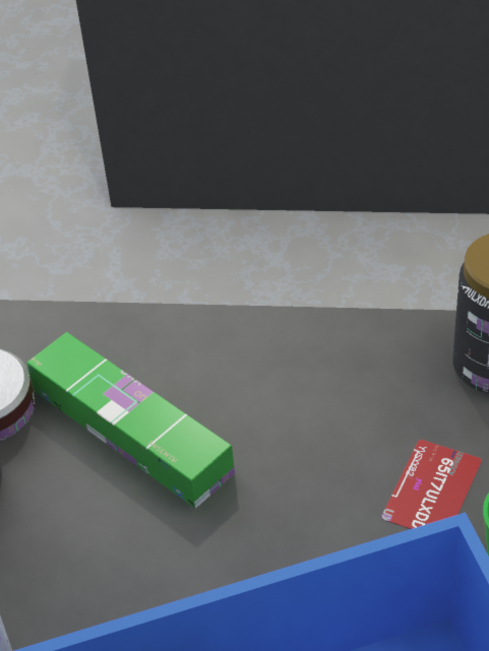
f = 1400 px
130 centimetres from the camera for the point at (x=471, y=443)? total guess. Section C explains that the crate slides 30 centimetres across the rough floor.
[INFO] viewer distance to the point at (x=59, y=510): 111 centimetres
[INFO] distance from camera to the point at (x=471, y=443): 114 centimetres
